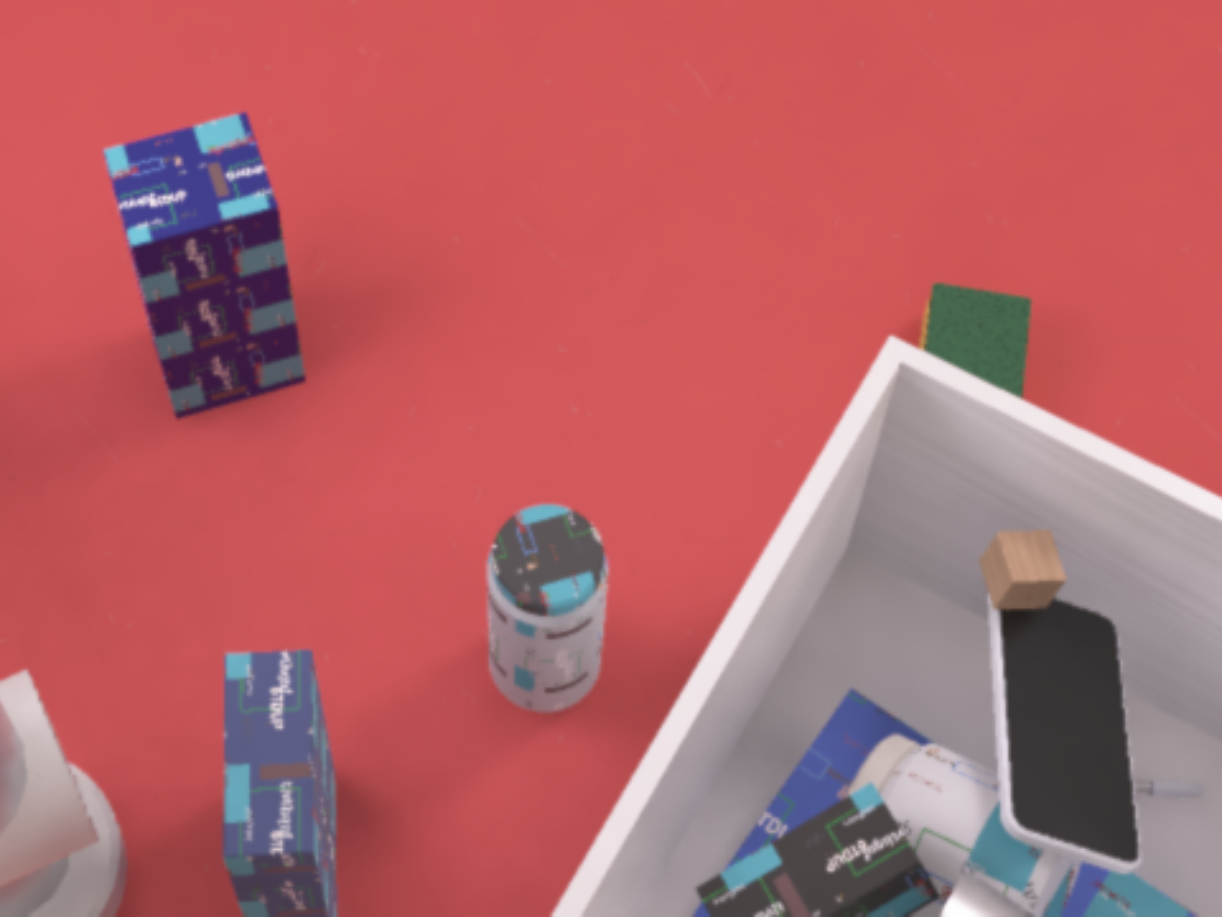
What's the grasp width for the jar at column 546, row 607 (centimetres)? 5.7
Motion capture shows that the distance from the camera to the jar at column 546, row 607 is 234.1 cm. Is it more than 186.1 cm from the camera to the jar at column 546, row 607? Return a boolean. True
